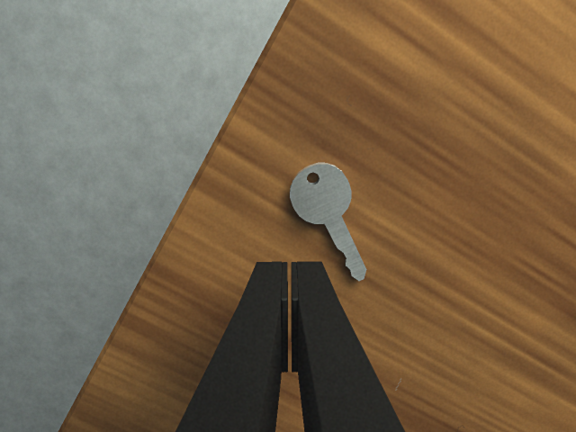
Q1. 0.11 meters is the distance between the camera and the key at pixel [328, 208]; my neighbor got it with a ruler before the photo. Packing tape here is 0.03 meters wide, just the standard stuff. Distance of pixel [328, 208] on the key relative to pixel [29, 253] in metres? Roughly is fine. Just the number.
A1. 1.28

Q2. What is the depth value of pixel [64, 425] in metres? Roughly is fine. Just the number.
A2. 0.14

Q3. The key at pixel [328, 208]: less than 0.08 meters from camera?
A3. No

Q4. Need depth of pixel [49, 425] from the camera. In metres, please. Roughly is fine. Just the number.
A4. 1.29

